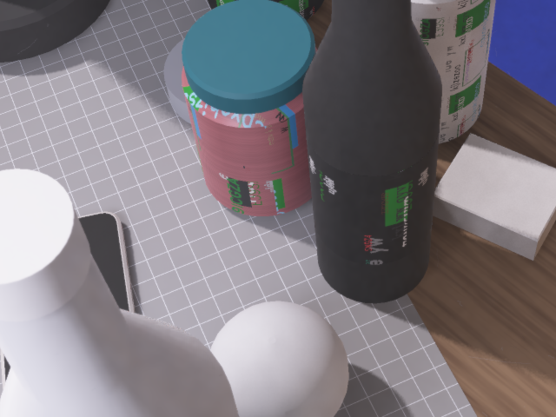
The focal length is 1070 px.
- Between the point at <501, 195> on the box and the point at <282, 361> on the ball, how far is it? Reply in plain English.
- From the point at <282, 361> on the ball to the point at <501, 195> on the box it is 7 in.
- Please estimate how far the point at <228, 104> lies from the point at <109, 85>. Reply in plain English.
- The segment joining the point at <228, 104> and the point at <109, 85> has a length of 6 in.
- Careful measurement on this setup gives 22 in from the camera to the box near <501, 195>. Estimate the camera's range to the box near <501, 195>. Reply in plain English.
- The box near <501, 195> is at a depth of 22 in.
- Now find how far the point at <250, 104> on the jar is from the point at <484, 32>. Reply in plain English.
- The direct distance between the point at <250, 104> on the jar and the point at <484, 32> works out to 5 in.
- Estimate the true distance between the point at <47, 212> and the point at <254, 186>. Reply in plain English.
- The vector from the point at <47, 212> to the point at <254, 186> has a length of 13 in.
